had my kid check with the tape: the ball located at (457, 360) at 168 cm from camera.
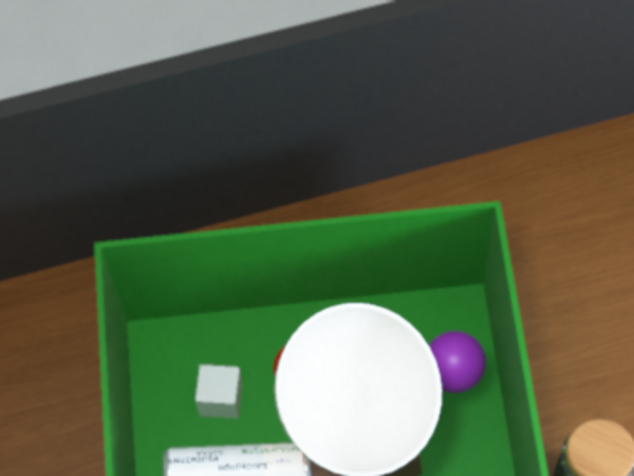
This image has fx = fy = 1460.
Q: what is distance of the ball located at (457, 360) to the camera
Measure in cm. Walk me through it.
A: Distance from the camera = 168.0 cm, as given
Answer: 168.0 cm
